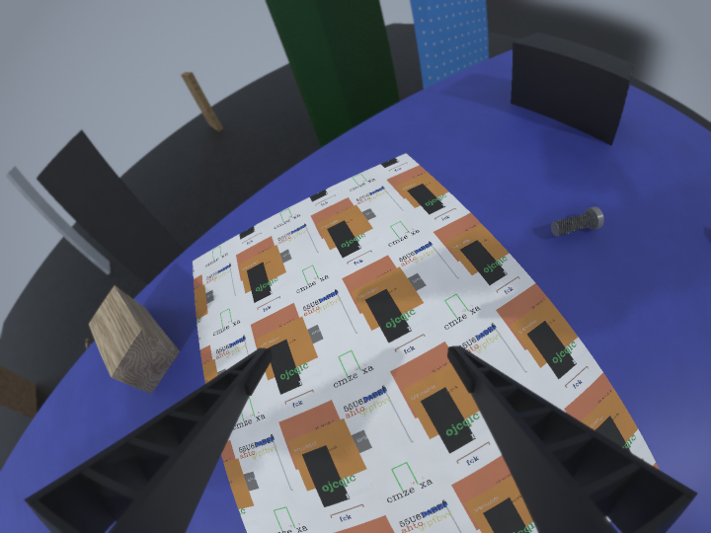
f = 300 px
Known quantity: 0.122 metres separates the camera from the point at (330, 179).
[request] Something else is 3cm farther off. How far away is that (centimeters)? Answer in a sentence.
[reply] Going by the figure you gave, it's 15.2cm.
